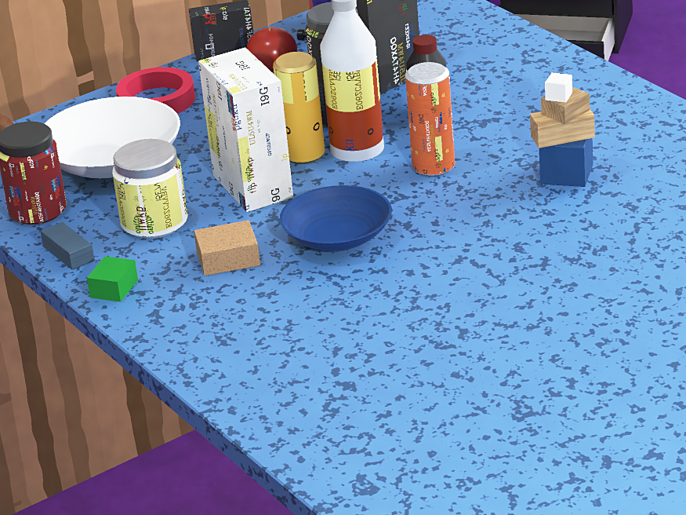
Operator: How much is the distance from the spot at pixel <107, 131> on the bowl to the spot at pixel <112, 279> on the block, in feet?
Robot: About 1.3 ft.
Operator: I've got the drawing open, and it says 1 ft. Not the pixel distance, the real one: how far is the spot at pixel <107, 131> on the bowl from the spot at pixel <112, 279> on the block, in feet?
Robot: 1 ft.
